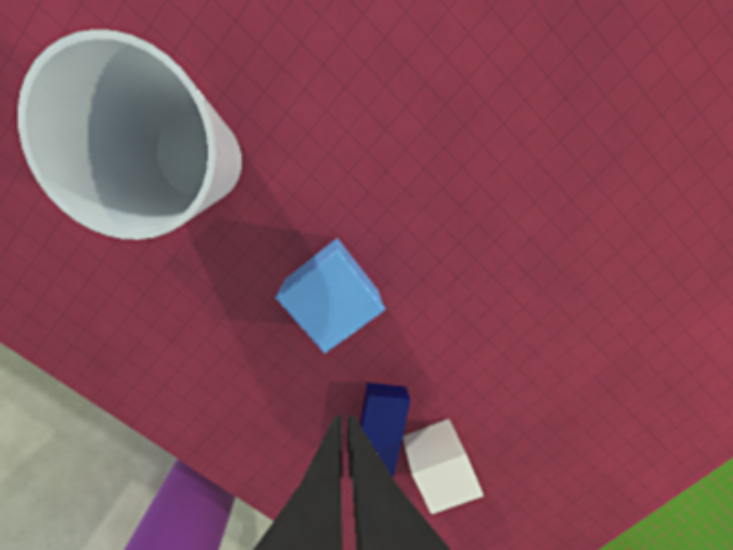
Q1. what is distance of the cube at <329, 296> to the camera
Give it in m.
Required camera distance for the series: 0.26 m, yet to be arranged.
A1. Approx. 0.221 m.

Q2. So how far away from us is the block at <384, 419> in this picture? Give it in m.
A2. Approx. 0.277 m.

